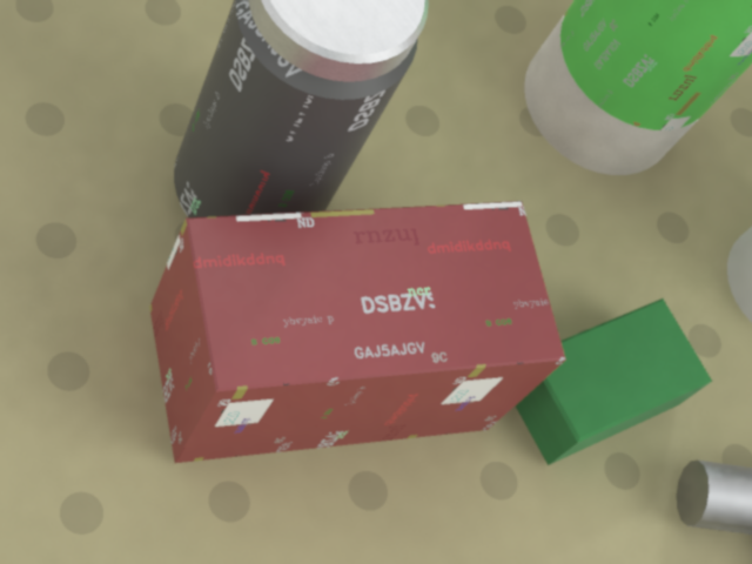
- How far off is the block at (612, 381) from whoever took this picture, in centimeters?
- The camera is 57.3 cm from the block at (612, 381).
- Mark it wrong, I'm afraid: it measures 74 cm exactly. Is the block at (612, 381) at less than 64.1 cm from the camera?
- no
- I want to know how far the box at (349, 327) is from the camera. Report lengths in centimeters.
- The camera is 64.4 cm from the box at (349, 327).
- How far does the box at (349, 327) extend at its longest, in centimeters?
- 19.3 cm end to end.
